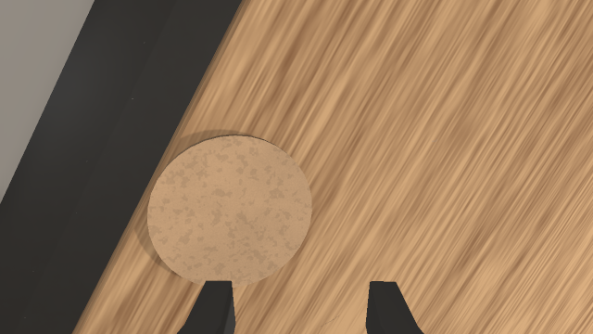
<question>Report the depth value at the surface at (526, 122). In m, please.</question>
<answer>0.239 meters.</answer>
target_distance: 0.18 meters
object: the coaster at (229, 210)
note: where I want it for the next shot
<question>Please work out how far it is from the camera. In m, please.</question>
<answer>0.195 meters.</answer>
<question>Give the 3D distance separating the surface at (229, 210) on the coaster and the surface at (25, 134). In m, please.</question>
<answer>0.832 meters.</answer>
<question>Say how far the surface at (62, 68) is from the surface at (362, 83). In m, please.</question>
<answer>0.863 meters.</answer>
